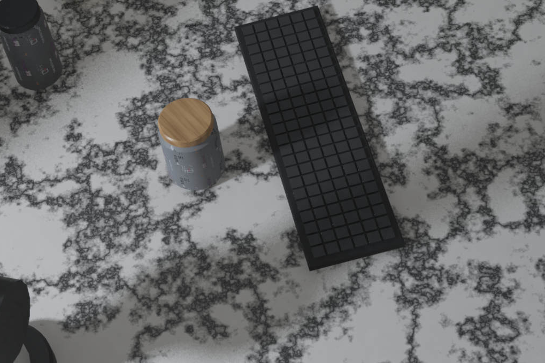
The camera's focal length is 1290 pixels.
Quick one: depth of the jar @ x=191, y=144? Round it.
171 centimetres
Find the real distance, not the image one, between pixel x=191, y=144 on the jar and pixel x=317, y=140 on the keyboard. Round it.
20 centimetres
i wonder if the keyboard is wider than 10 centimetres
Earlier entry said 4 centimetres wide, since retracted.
yes
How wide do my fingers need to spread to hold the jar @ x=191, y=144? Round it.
8 centimetres
